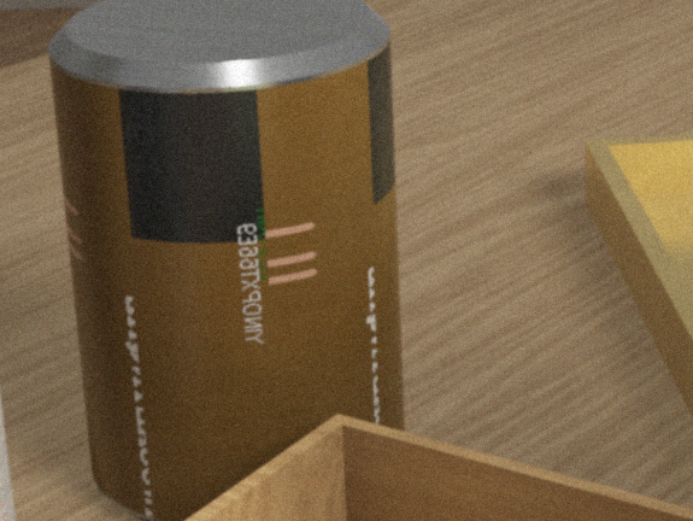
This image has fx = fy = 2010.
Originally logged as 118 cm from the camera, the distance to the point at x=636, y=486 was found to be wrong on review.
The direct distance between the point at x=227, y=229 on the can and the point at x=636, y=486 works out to 12 cm.
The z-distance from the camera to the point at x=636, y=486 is 46 cm.
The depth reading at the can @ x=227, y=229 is 42 cm.
